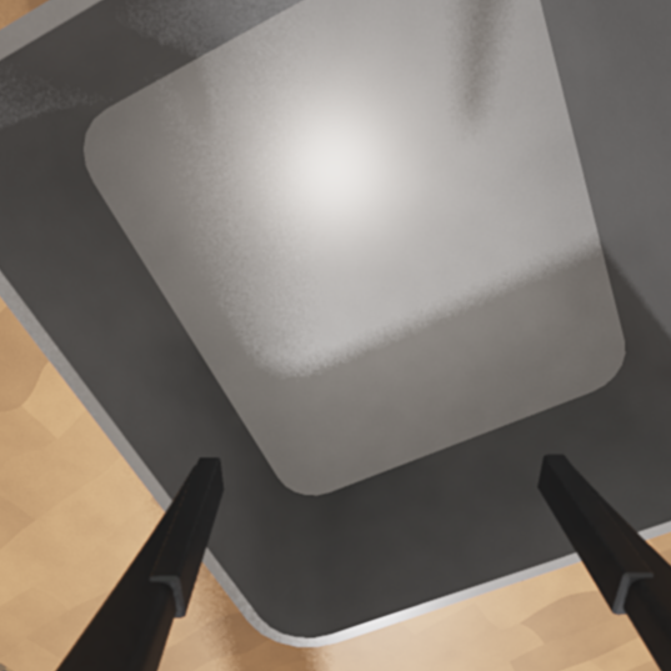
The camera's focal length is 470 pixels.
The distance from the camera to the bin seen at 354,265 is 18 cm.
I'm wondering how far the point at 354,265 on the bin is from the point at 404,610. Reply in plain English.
Straight line: 12 cm.
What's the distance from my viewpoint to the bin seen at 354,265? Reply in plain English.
The camera is 18 cm from the bin seen at 354,265.
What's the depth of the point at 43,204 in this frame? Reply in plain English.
13.4 cm.
